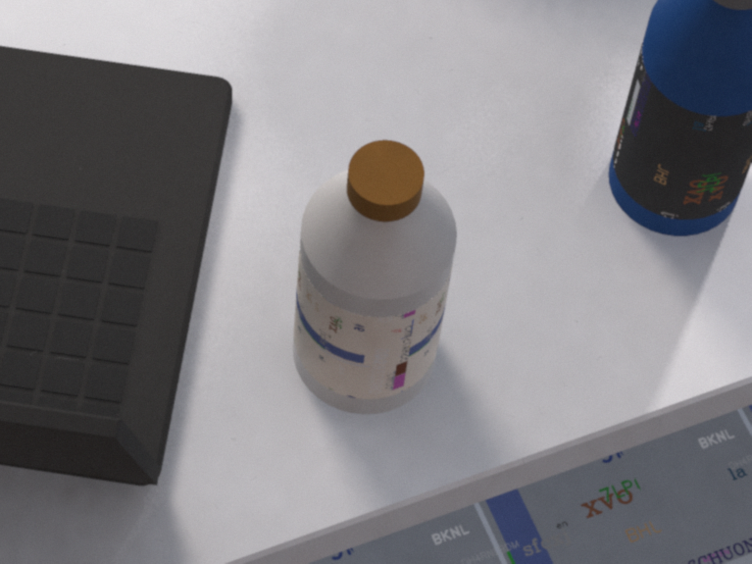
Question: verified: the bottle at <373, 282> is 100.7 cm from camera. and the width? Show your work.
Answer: Depth ≈ 100.7 cm (given)
Edge pixels: (298, 267), (448, 286)
Size in pixels = sqrt((448 - 298)^2 + (286 - 267)^2) = 151 px
Focal length ≈ 2460 px
True size = depth * size in pixels / focal length = 100.7 * 151 / 2460 = 6.2 cm
